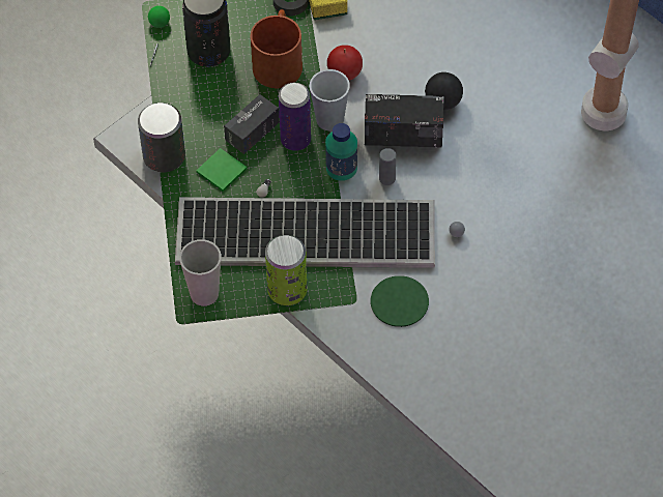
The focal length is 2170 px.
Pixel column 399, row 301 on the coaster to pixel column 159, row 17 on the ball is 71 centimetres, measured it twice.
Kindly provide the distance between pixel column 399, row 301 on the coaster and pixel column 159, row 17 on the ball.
71 centimetres

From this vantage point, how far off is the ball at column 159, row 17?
385 centimetres

